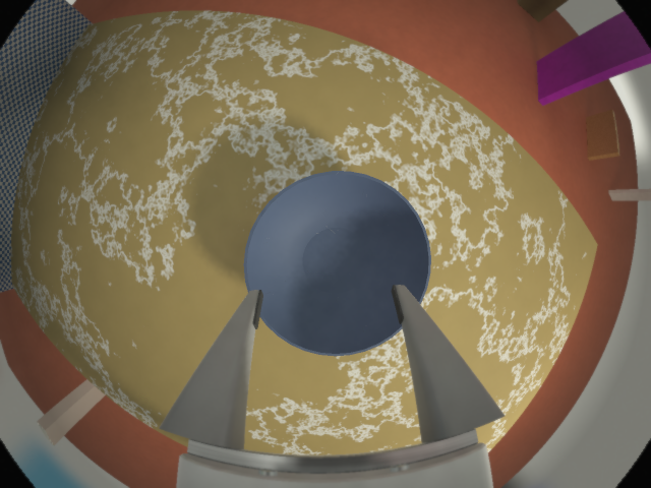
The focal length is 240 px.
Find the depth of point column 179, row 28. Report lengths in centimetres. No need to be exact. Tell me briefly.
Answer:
Around 22 cm.
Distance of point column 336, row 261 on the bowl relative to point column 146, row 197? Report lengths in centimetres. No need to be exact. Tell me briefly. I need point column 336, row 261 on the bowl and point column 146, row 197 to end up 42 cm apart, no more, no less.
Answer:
Somewhere around 27 cm.
